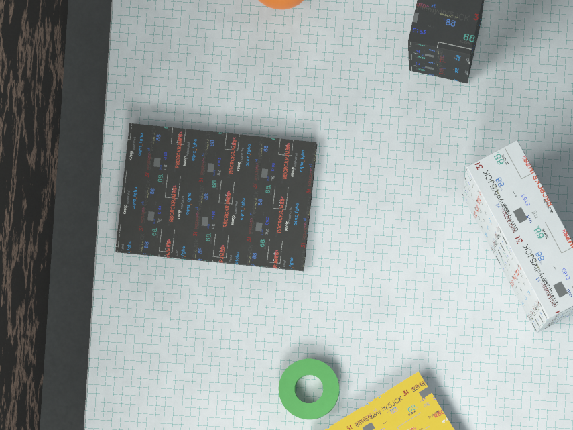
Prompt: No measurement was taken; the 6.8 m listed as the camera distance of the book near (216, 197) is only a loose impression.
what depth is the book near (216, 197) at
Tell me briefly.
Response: Roughly 3.1 m.

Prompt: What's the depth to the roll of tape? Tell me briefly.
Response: Looks like 3.1 m.

